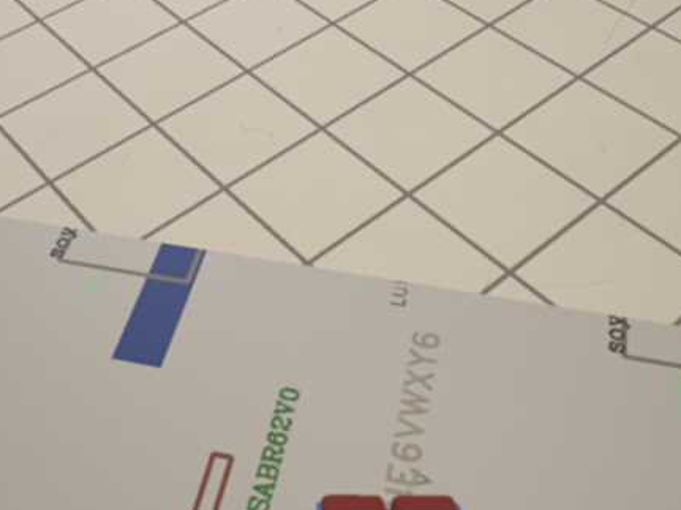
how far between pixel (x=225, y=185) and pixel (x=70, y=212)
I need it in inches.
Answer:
2.1 inches.
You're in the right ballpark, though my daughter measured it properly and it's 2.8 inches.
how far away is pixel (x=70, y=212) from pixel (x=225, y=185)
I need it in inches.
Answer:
2.8 inches.
